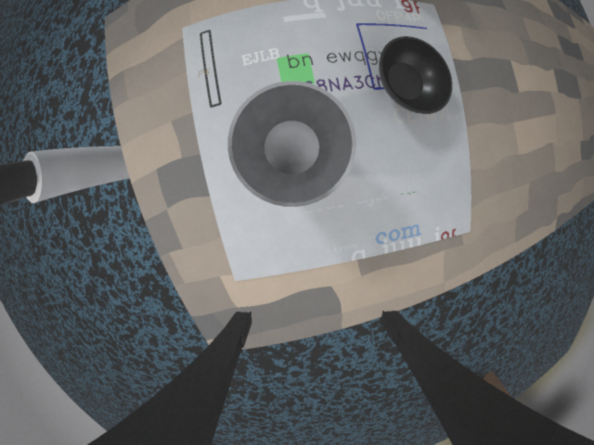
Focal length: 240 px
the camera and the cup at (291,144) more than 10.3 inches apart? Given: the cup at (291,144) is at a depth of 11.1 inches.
yep
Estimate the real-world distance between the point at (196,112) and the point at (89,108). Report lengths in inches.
approx. 60.9 inches
